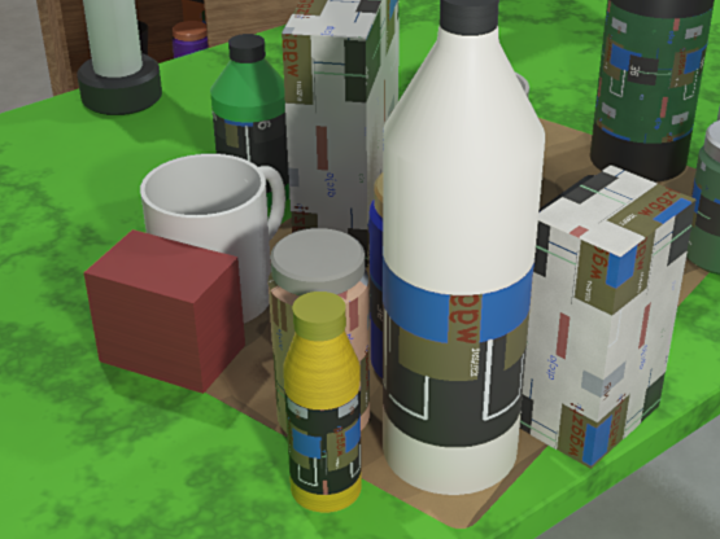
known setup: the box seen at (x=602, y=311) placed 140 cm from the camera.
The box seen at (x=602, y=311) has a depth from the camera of 140 cm.
